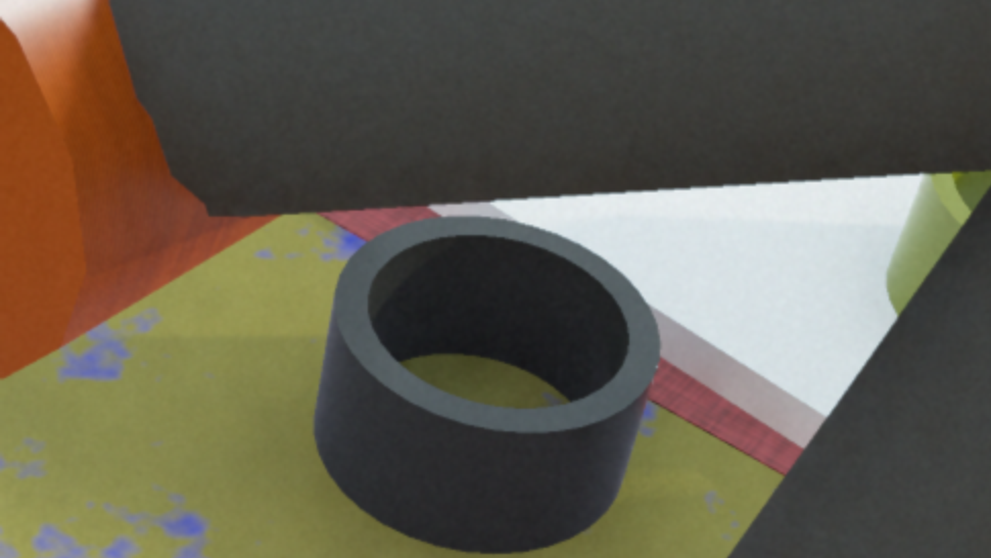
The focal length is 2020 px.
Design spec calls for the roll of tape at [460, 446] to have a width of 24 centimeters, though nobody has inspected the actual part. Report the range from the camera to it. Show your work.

Physical size: about 9.1 cm
Opposite edges: (327, 337), (635, 431)
Size in pixels = sqrt((635 - 327)^2 + (431 - 337)^2) = 322 px
Depth = focal length * physical size / size in pixels = 2020 * 9.1 / 322 = 57.1 cm
